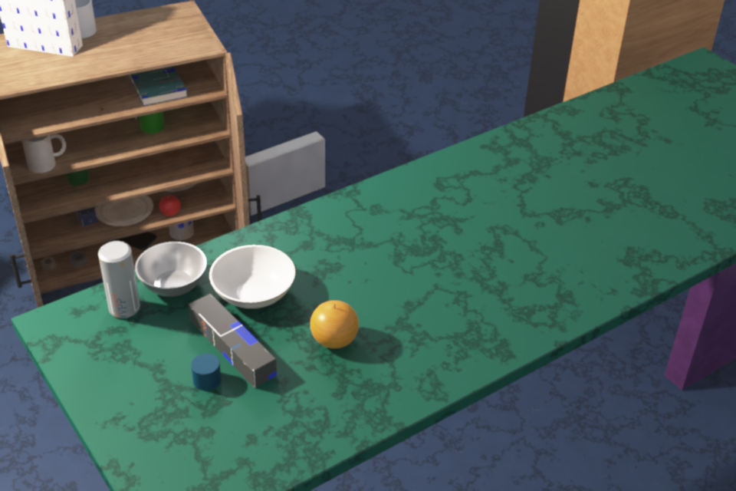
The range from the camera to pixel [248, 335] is 6 ft.
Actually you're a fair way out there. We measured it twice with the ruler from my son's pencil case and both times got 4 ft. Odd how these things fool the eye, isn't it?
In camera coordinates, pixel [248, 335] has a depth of 4 ft.
